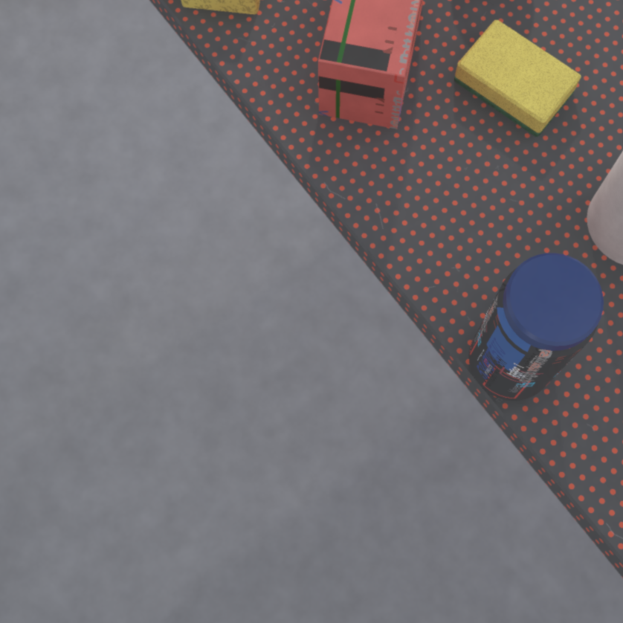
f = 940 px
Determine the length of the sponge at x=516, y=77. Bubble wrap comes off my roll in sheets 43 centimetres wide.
Somewhere around 9 centimetres.
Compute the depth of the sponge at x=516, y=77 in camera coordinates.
The depth is 76 centimetres.
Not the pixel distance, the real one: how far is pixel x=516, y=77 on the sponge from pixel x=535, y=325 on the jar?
I'd say 28 centimetres.
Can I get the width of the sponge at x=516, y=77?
Probably around 6 centimetres.
